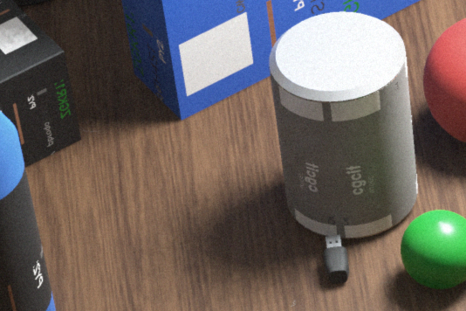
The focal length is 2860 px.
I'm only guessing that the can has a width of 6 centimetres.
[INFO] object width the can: 7 centimetres
